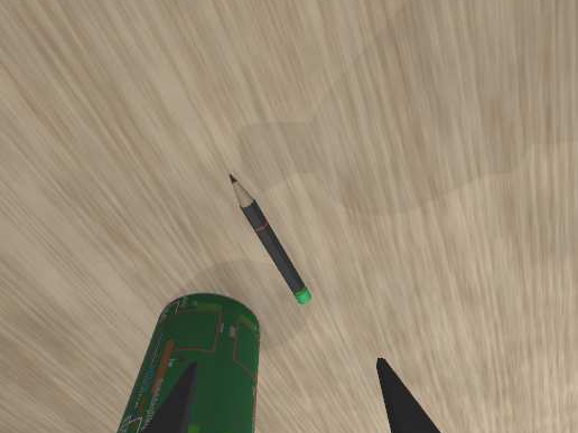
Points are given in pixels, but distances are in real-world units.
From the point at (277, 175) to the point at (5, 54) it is 126 mm.
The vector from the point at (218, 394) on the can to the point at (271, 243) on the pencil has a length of 78 mm.
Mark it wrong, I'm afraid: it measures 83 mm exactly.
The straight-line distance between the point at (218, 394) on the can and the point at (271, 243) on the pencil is 83 mm.
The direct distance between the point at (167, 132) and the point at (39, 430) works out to 319 mm.
